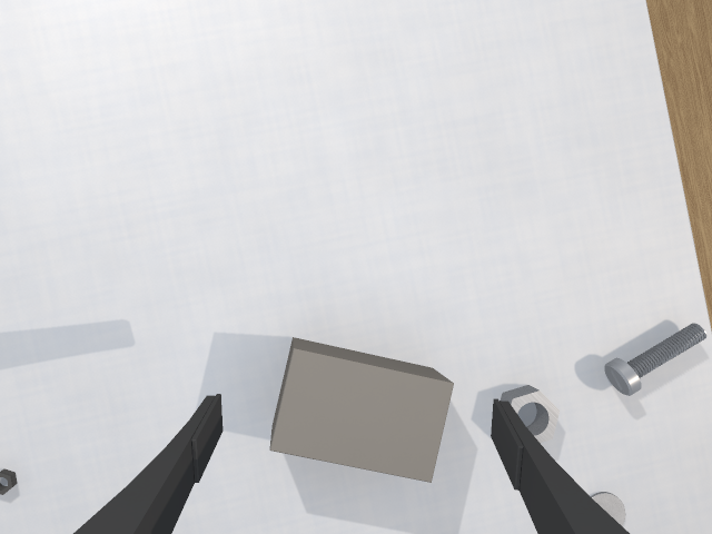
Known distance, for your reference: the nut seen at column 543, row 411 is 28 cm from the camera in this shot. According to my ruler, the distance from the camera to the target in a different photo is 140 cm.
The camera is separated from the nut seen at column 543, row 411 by 28 cm.
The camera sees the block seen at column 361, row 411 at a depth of 24 cm.
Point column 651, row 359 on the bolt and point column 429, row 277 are 12 cm apart.
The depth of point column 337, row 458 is 24 cm.
